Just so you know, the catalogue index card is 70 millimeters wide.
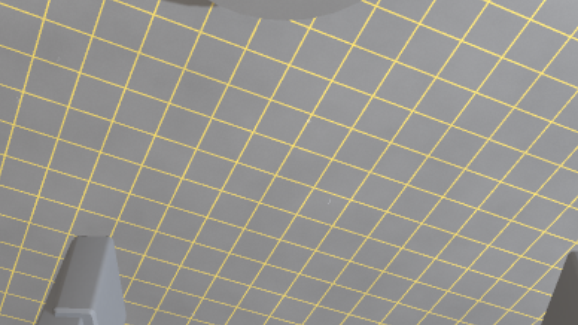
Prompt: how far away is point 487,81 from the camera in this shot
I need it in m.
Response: 0.334 metres

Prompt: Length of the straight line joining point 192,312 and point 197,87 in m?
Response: 0.154 metres

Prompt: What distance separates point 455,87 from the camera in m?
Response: 0.336 metres

